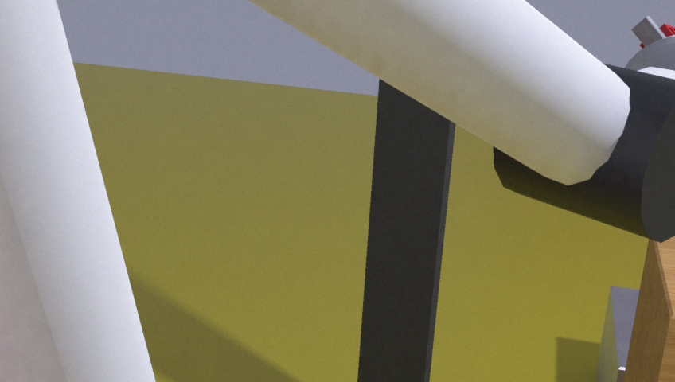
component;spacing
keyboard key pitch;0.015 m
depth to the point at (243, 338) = 2.45 m
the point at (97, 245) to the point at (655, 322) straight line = 1.239 m
